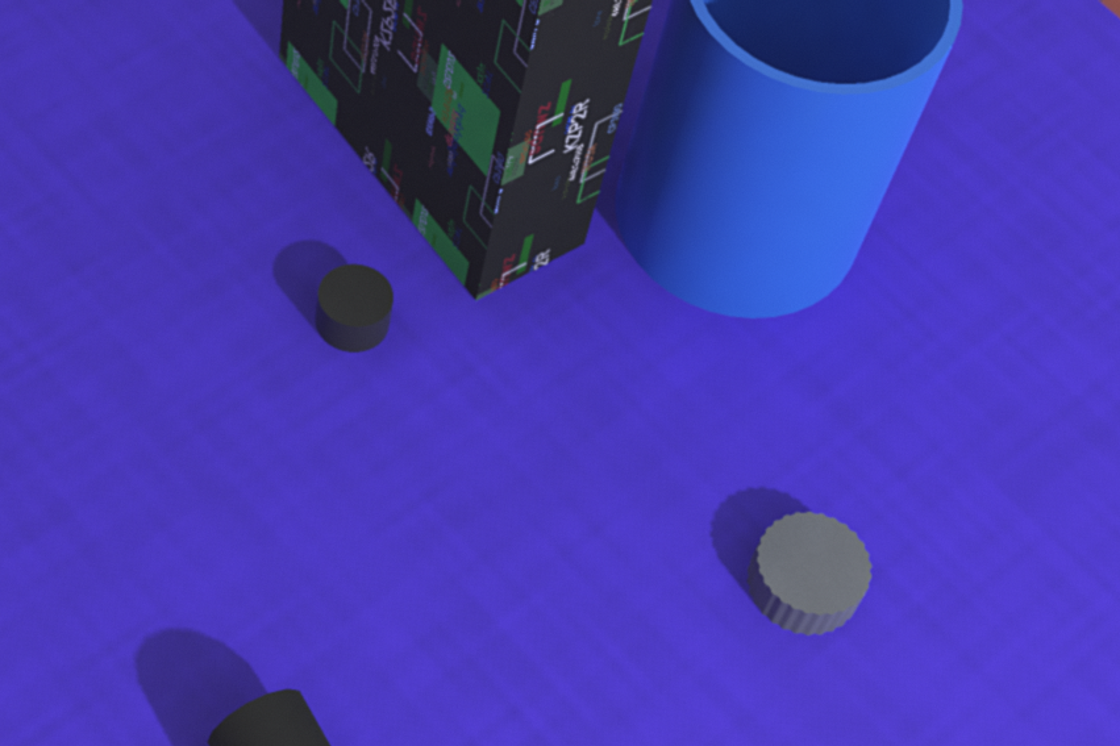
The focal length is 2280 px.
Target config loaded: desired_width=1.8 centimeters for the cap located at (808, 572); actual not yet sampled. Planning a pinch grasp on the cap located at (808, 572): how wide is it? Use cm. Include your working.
Distance ~ 56.6 cm
Edges: (758, 544), (858, 602)
Span in pixels = sqrt((858 - 758)**2 + (602 - 544)**2) = 116 px
Actual span = distance * span in pixels / focal length = 56.6 * 116 / 2280 = 2.9 cm
